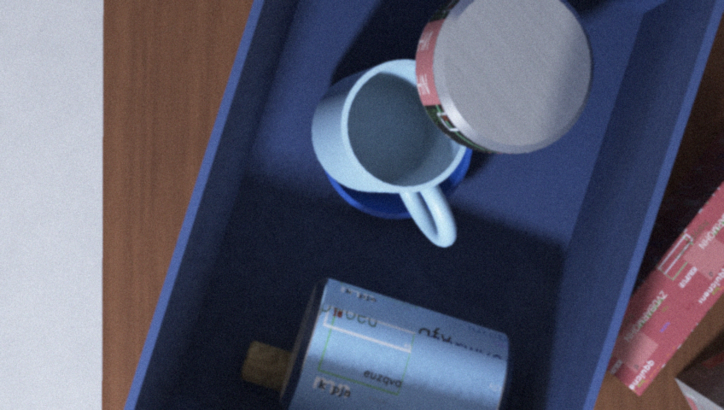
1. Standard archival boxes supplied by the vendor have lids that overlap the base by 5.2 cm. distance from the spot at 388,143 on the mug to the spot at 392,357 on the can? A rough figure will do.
approximately 13 cm
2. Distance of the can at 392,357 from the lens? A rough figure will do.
approximately 64 cm
